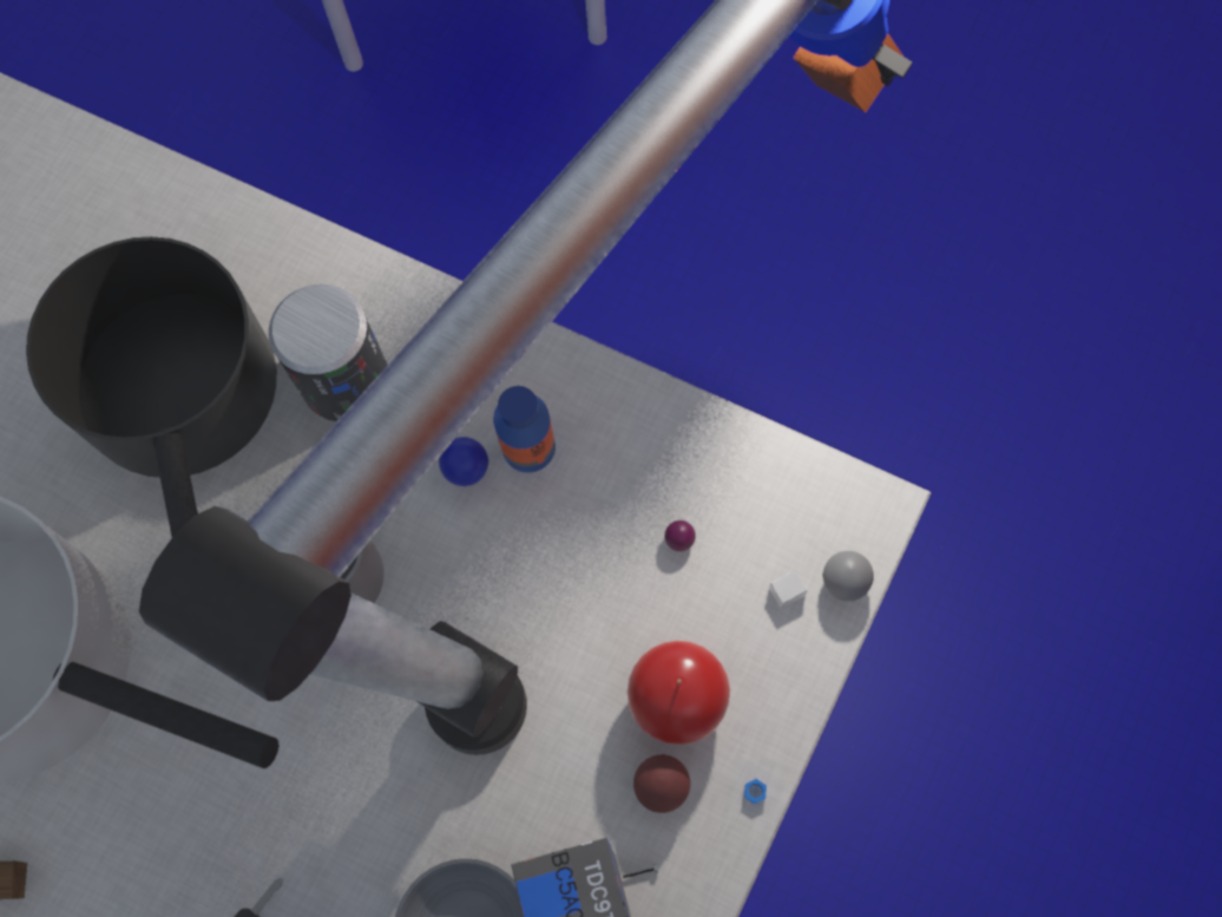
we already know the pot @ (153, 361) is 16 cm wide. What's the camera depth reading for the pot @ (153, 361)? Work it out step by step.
True size ≈ 16.0 cm (given)
Edge pixels: (68, 266), (241, 447)
Size in pixels = √((241 - 68)² + (447 - 266)²) = 250 px
Focal length ≈ 1450 px
Depth = focal length · true size / size in pixels = 1450 · 16.0 / 250 = 92.8 cm
